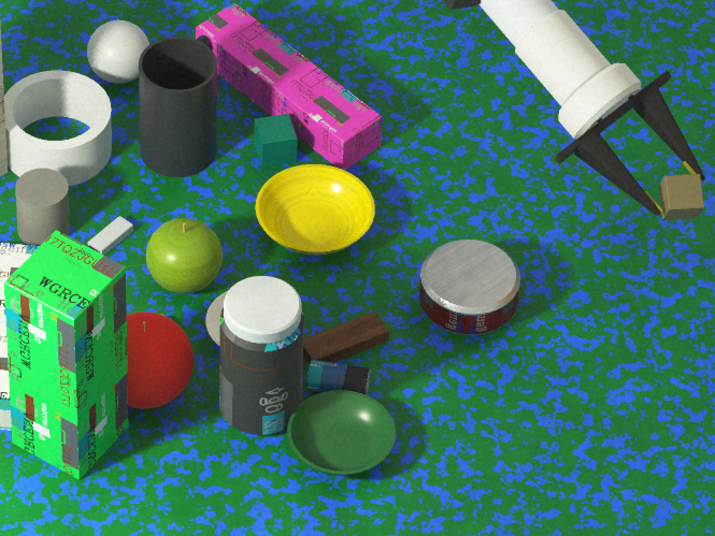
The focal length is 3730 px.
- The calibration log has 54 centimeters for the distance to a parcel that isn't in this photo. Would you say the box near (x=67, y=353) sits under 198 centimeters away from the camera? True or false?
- false
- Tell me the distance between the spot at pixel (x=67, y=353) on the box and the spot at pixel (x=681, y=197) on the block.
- 54 centimeters
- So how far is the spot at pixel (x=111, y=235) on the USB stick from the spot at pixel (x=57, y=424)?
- 26 centimeters
